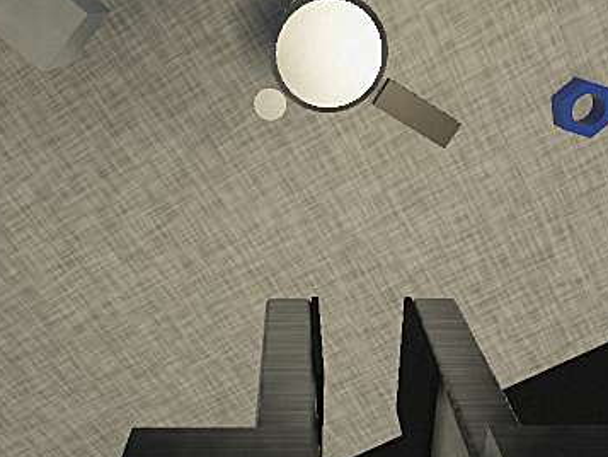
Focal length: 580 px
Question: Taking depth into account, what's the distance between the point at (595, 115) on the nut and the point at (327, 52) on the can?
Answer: 24.6 cm.

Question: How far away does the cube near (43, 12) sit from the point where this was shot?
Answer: 37.1 cm.

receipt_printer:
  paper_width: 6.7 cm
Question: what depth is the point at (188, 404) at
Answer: 55.6 cm.

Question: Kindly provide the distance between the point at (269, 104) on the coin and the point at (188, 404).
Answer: 29.6 cm.

